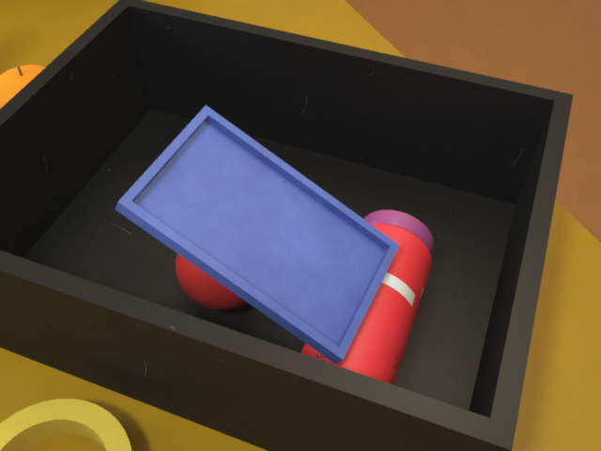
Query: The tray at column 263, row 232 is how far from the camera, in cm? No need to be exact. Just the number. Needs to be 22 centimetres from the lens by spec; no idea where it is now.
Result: 42
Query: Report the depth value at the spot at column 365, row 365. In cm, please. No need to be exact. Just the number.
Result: 40
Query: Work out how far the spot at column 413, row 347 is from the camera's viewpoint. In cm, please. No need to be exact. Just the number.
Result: 48
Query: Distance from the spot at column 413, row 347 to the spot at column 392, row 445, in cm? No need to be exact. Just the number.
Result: 13
